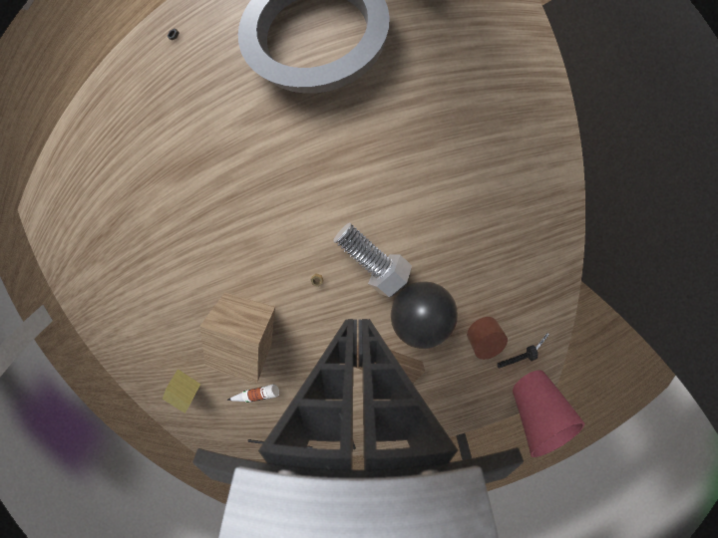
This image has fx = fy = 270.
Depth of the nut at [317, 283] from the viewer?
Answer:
23.1 centimetres
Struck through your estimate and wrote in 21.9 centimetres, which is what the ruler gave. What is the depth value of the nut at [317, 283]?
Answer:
21.9 centimetres
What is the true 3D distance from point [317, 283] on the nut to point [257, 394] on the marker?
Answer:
17.1 centimetres
